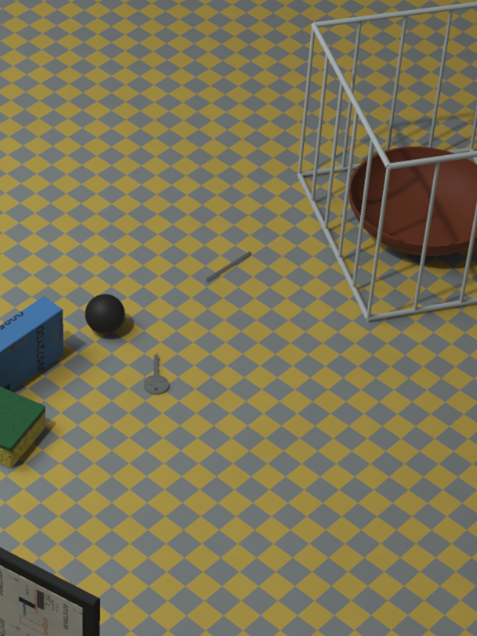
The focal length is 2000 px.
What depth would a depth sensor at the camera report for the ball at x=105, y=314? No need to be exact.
about 7 feet

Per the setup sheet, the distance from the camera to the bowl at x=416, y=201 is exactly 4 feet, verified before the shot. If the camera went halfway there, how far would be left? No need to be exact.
2 feet

